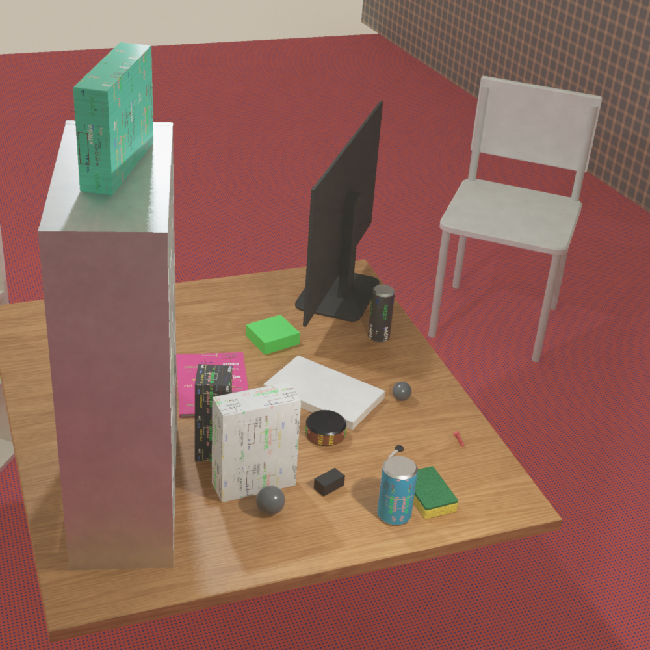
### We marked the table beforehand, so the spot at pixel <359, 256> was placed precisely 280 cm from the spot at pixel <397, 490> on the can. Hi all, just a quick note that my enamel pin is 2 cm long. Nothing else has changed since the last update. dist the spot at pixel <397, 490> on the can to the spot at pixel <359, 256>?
280 cm

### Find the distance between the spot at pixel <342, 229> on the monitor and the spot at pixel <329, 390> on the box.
51 cm

